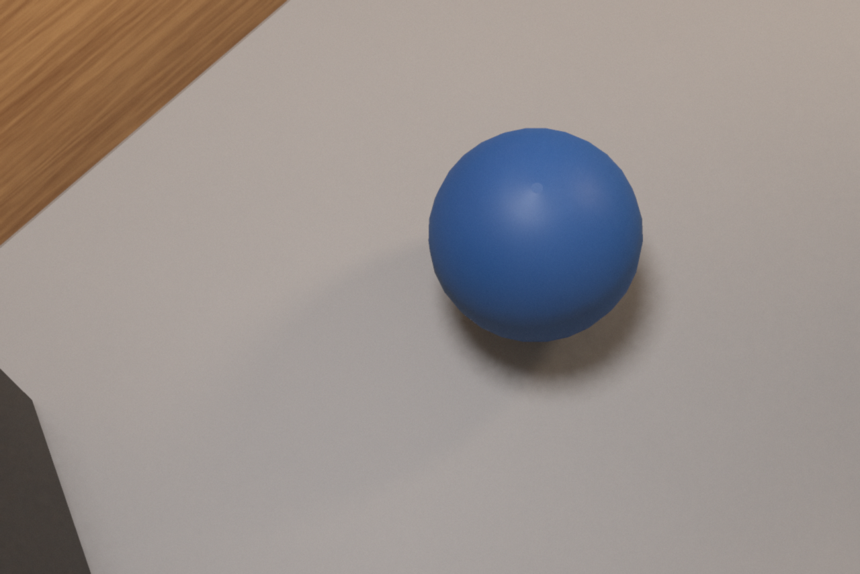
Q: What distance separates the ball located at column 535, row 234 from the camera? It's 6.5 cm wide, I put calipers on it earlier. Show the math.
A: Real span = 6.5 cm (as stated)
Endpoints: (428, 235), (642, 235)
Span in the image = 642 − 428 = 214 px
Focal length ≈ 1430 px
Distance from the camera = focal length × real span / span in the image = 1430 × 6.5 / 214 = 43.4 cm
